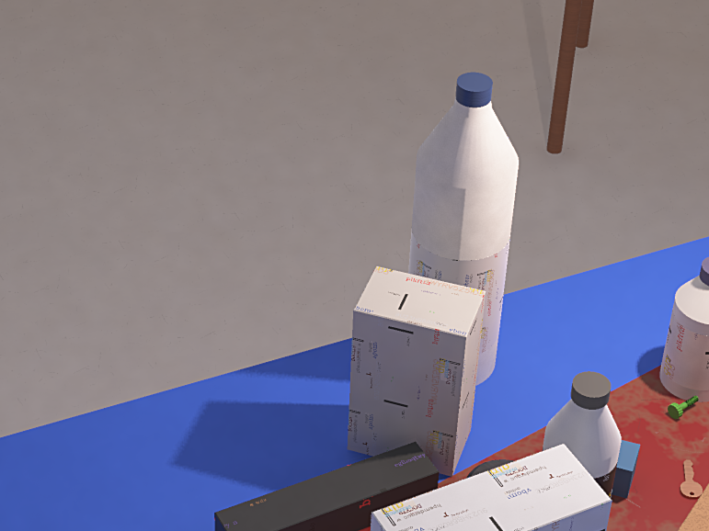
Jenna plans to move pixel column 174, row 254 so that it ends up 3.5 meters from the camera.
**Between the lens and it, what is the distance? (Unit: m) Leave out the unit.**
2.9

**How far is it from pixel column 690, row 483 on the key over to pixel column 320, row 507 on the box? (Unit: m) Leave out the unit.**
0.3

